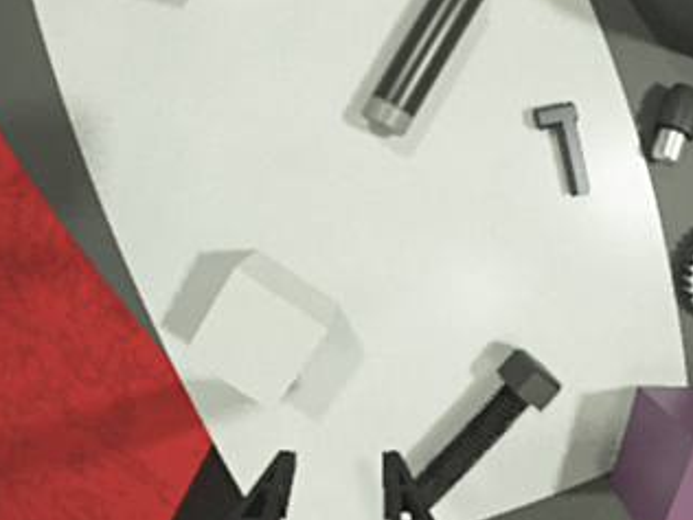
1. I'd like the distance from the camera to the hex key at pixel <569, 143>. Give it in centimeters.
The scene depth at the hex key at pixel <569, 143> is 18.6 cm.
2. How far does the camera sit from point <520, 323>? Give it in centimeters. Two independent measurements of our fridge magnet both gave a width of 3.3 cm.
In camera coordinates, point <520, 323> has a depth of 20.8 cm.
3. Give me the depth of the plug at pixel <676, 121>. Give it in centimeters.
The camera is separated from the plug at pixel <676, 121> by 17.4 cm.
